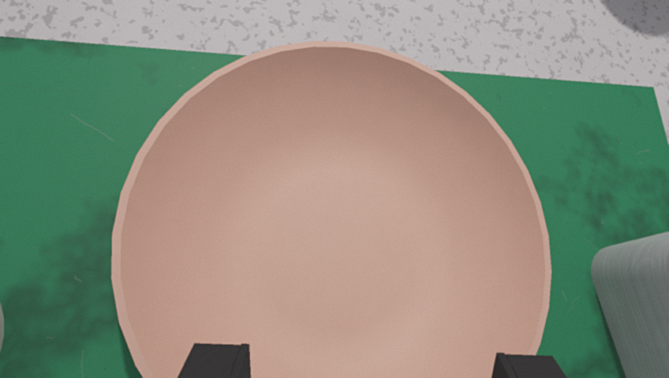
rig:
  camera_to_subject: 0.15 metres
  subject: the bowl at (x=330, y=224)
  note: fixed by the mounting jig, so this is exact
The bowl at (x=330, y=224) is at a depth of 0.15 metres.
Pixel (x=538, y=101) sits 0.187 metres from the camera.
